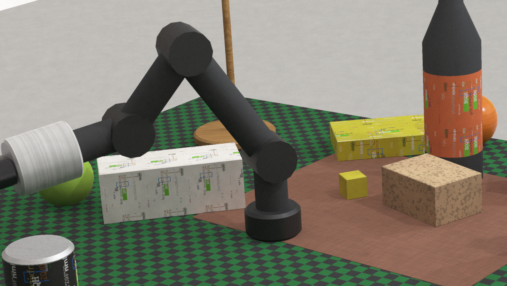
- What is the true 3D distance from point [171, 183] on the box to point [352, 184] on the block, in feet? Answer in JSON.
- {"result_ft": 0.8}
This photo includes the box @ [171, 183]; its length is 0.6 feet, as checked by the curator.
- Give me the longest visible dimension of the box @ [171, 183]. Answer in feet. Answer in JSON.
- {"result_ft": 0.6}
